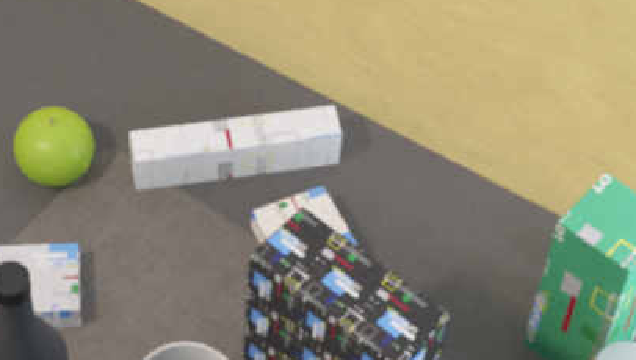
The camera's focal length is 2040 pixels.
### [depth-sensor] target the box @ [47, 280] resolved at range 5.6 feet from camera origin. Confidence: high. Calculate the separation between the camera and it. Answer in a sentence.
The scene depth at the box @ [47, 280] is 5.6 feet.

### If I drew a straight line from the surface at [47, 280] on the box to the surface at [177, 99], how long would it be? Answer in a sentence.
The Euclidean distance from the surface at [47, 280] on the box to the surface at [177, 99] measures 0.8 feet.

